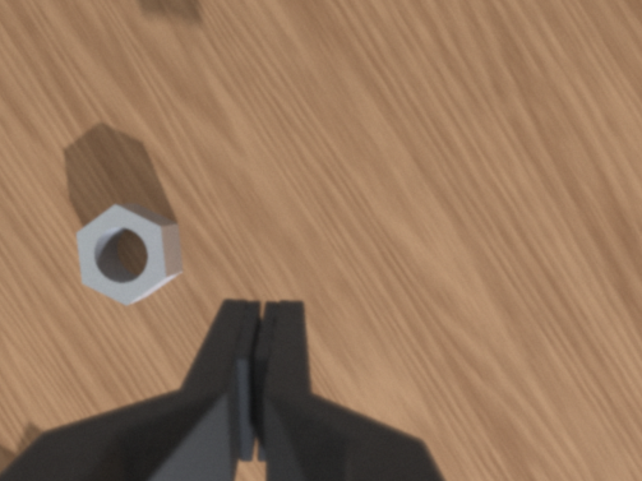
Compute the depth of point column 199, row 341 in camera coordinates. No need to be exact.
approx. 6 inches
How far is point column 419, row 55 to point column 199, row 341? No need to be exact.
approx. 4 inches
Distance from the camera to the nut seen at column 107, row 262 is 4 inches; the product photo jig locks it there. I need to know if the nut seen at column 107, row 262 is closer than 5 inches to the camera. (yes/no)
yes
